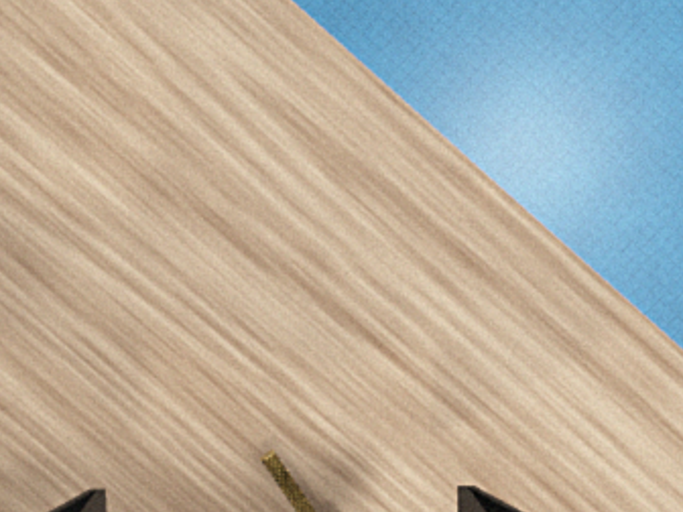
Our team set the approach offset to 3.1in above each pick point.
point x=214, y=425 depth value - 6.7in
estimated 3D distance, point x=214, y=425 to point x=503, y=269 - 3in
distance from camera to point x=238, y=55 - 6.5in
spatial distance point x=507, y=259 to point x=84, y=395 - 4in
